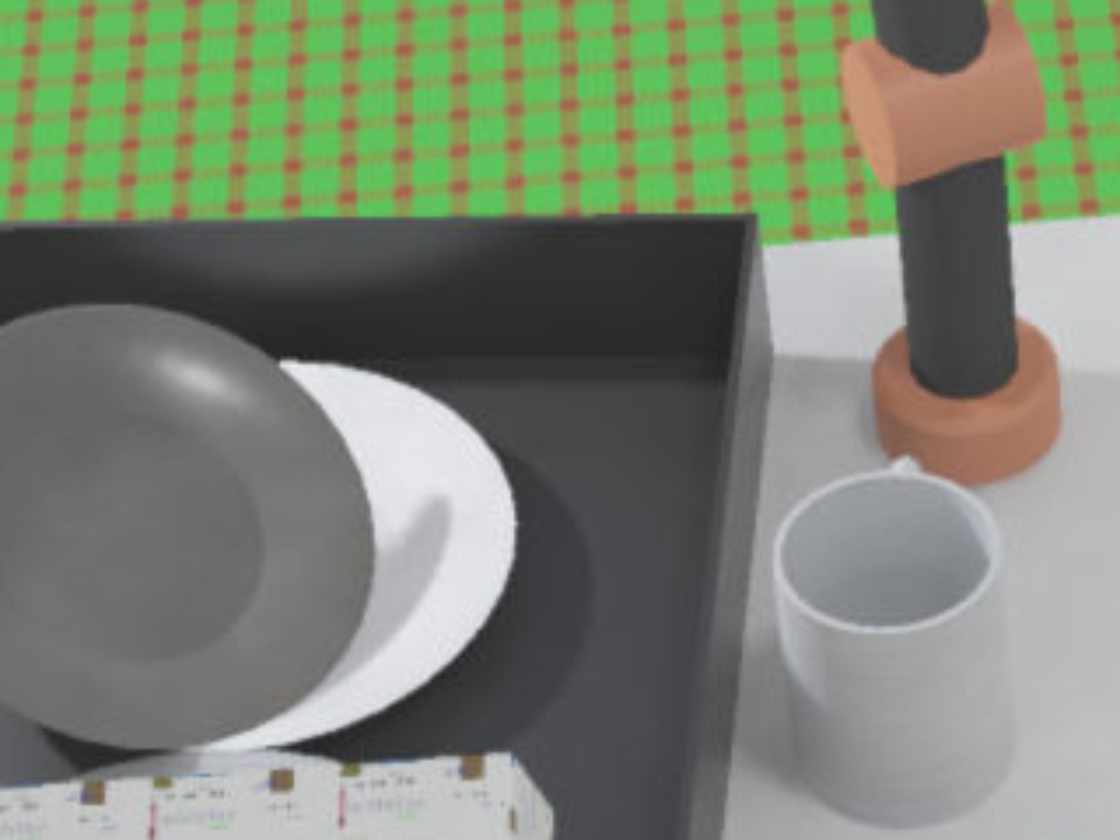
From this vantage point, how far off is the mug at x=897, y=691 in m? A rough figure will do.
1.9 meters
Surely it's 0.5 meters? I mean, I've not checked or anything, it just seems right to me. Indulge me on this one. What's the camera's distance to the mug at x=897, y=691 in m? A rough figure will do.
1.9 meters
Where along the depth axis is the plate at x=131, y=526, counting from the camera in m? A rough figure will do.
2 meters
